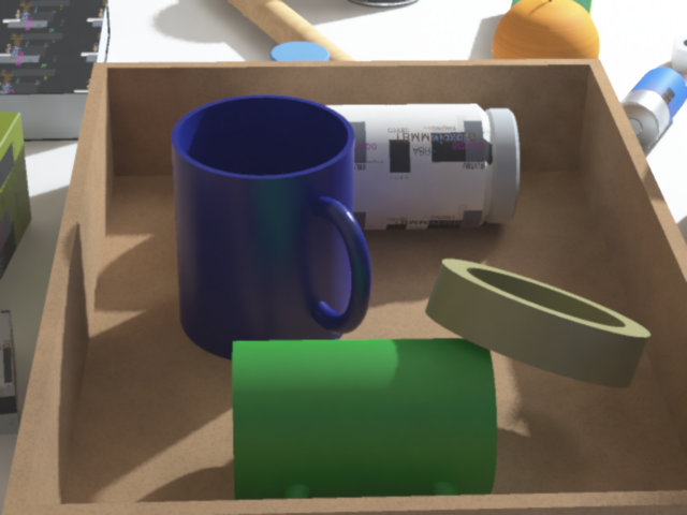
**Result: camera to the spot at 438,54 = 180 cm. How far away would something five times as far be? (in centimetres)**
900

